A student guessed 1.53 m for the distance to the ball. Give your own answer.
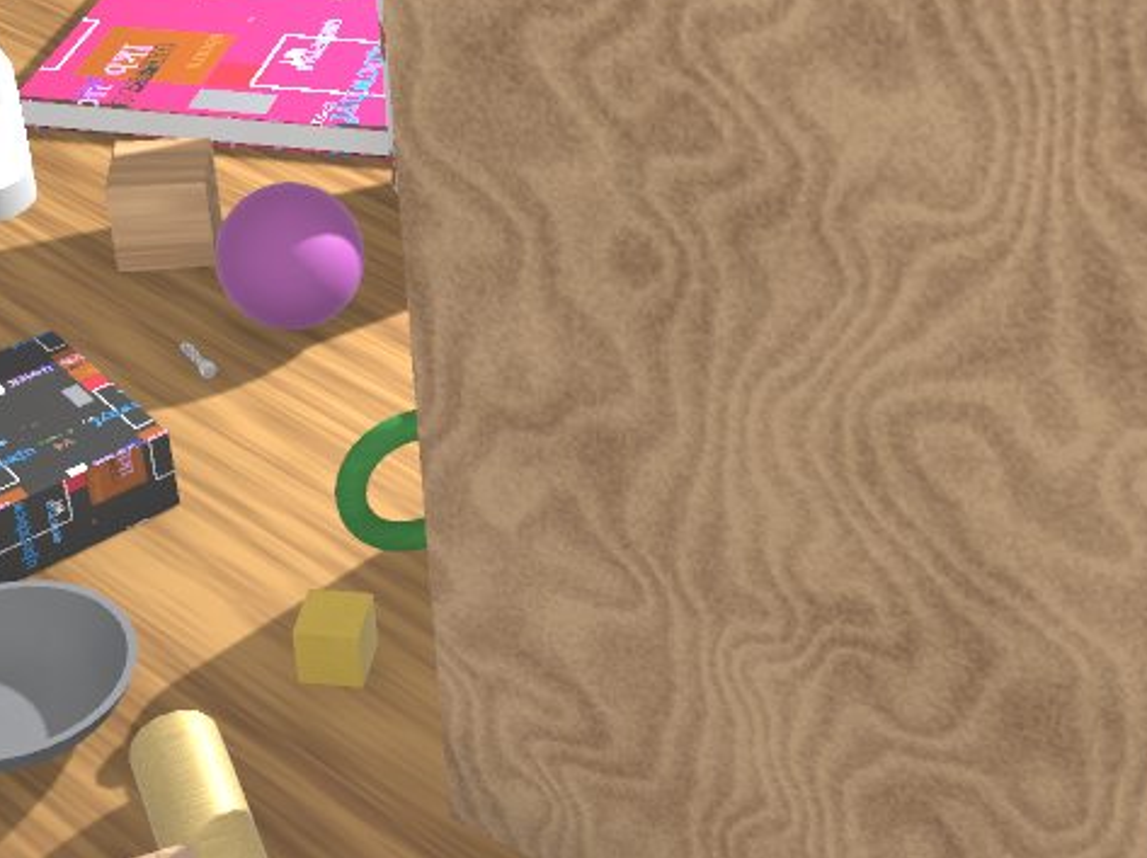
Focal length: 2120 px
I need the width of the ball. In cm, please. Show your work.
Distance ≈ 79.8 cm
Endpoints: (217, 255), (362, 255)
Size in pixels = 362 − 217 = 145 px
True size = distance × size in pixels ÷ focal length = 79.8 × 145 ÷ 2120 = 5.5 cm
